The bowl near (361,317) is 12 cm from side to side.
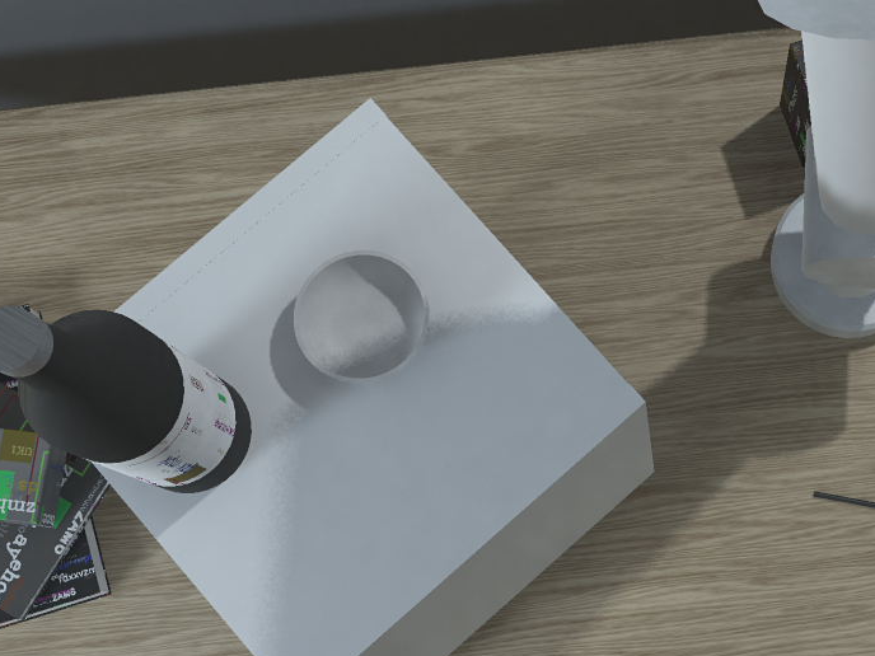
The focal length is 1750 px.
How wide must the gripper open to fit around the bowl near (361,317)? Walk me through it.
Real size = 12.0 cm (your figure)
So the width is 12.0 cm.
